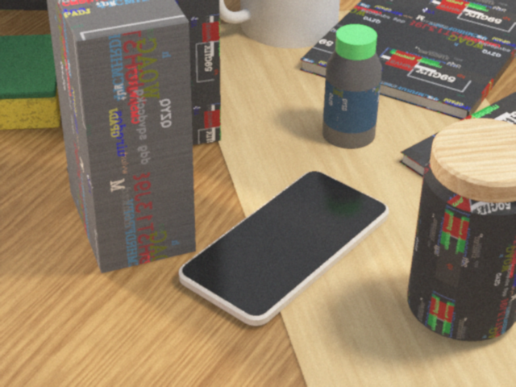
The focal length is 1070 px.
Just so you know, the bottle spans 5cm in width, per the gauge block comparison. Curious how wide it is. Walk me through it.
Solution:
True size ~ 5.0 cm (as stated)
There's nothing to calculate: the width is 5.0 cm.
